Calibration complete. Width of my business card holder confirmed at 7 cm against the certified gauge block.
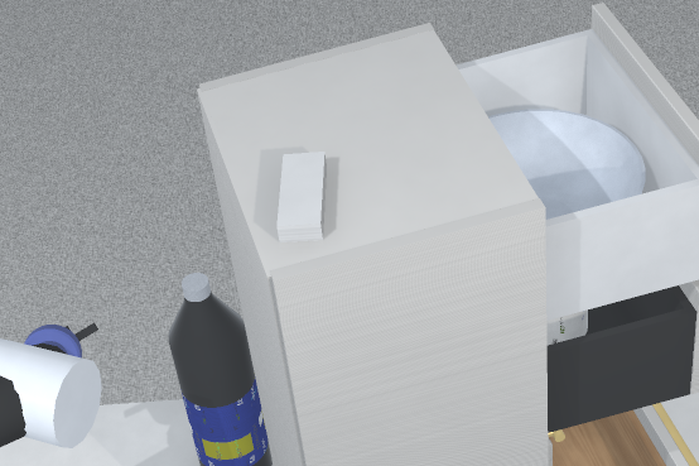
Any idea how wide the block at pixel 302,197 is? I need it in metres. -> Approximately 0.04 metres.
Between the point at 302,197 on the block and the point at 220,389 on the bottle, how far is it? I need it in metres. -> Approximately 0.51 metres.
